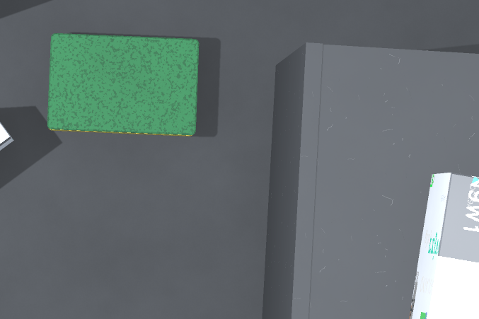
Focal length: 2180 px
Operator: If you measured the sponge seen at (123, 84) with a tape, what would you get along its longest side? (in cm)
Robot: About 11 cm, I think.
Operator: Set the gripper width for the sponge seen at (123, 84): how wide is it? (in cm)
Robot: Just about 7 cm.
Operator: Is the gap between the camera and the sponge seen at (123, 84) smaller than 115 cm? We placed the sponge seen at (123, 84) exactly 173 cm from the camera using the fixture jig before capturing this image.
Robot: No.
